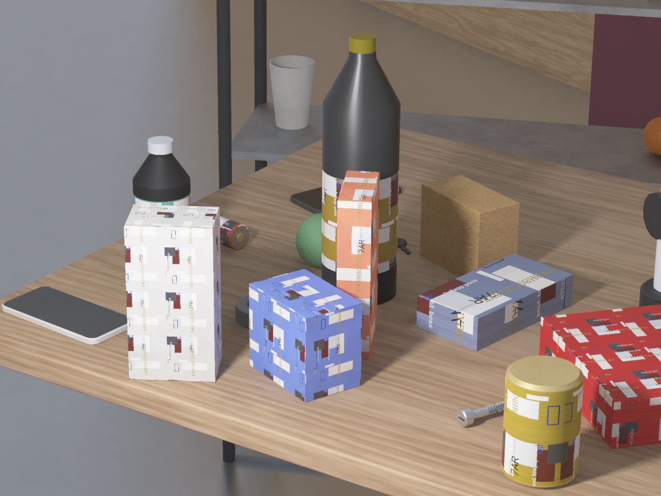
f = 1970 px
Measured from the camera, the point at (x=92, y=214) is 4.53 m away.
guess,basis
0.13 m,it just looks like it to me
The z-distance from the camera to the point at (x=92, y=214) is 4.53 m.
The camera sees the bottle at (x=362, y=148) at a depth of 2.2 m.
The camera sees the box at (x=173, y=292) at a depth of 2.06 m.
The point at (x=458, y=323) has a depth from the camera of 2.18 m.
